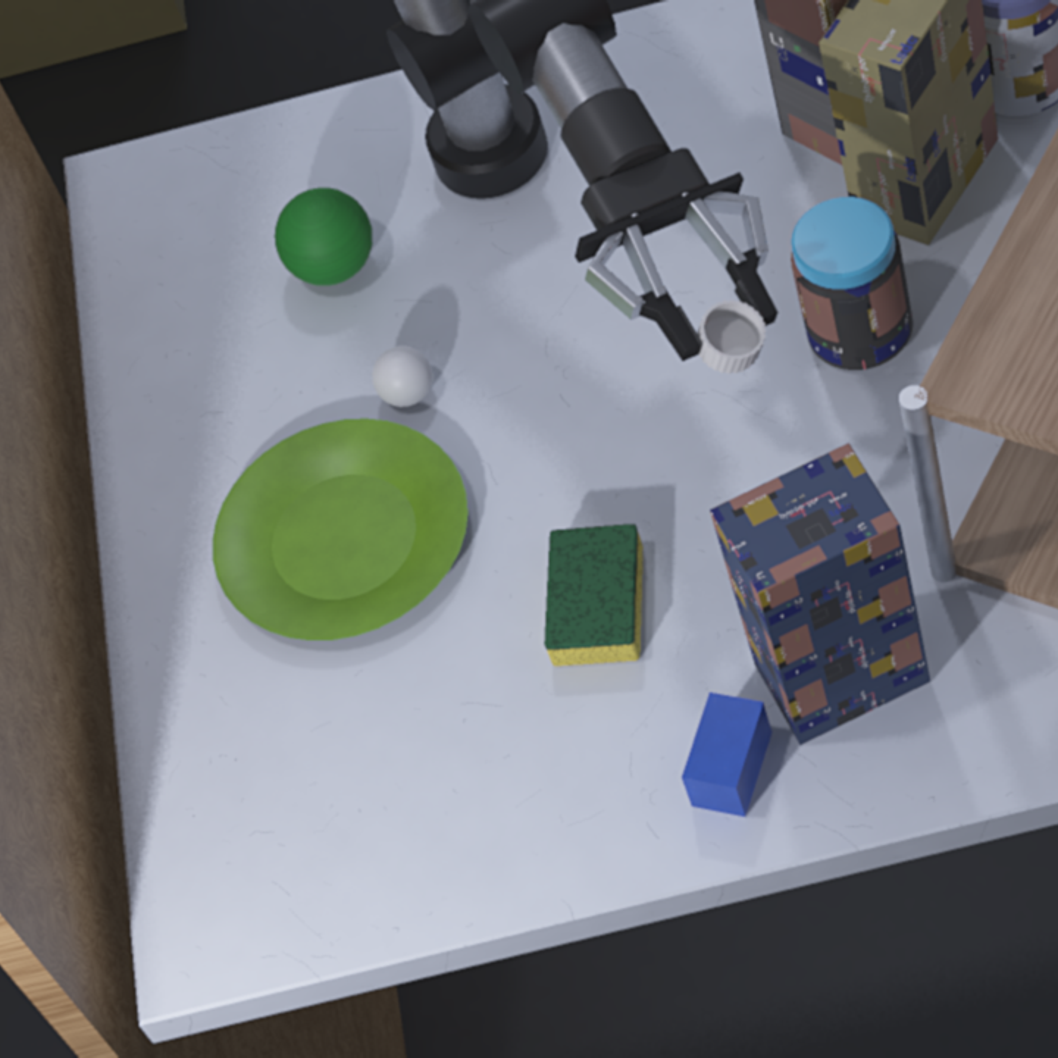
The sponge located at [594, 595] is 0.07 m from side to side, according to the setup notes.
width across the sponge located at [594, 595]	0.07 m.
